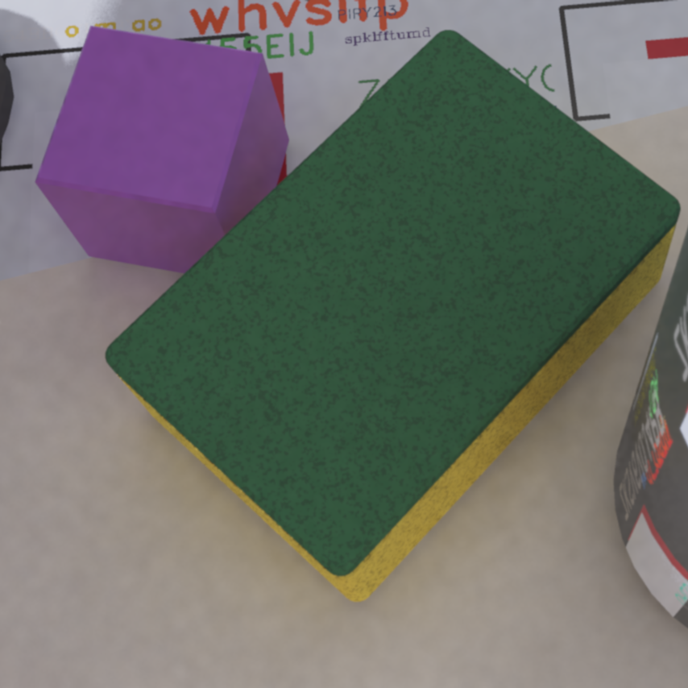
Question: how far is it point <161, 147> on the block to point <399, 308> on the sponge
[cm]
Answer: 6.6

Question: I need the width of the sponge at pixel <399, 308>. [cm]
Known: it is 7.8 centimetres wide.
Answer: 7.8

